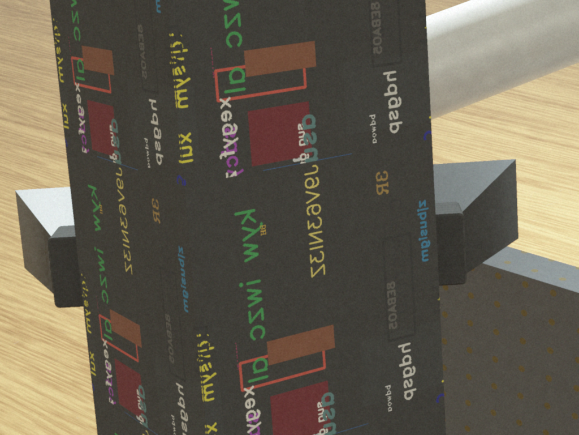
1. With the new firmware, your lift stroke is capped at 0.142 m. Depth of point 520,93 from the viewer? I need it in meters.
3.346 m
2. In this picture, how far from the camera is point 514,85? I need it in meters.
0.613 m
